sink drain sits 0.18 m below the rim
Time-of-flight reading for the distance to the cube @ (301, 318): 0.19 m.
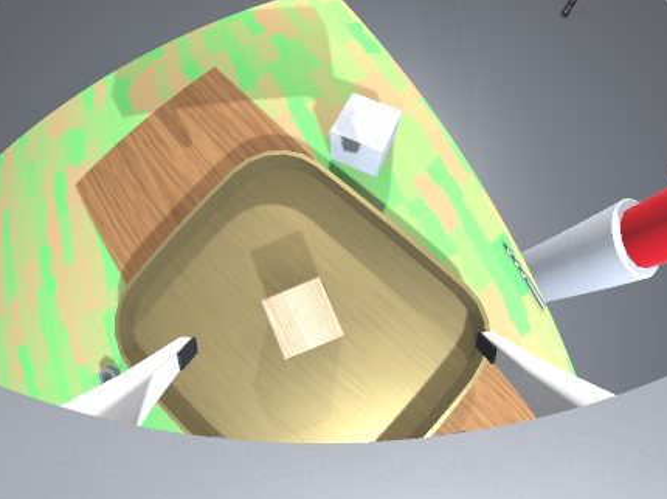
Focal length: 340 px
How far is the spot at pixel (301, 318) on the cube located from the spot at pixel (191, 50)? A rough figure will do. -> 0.29 m
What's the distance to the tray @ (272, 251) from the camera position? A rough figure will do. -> 0.24 m
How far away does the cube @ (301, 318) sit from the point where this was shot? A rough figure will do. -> 0.19 m
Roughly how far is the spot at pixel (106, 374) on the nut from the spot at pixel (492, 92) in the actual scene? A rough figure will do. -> 1.26 m
